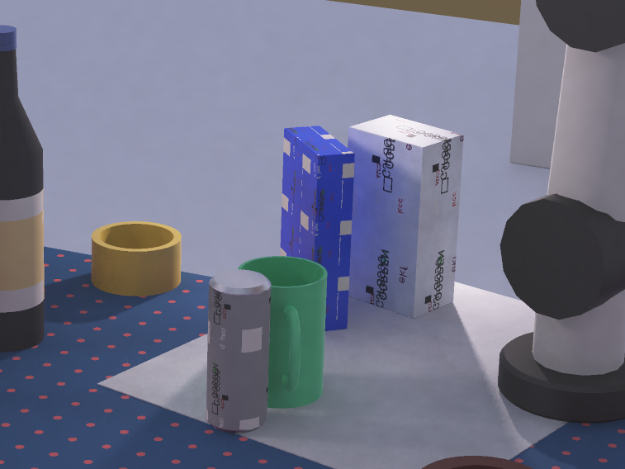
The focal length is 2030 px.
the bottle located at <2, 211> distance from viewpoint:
1.9 meters
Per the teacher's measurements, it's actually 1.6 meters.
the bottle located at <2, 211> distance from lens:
1.6 meters
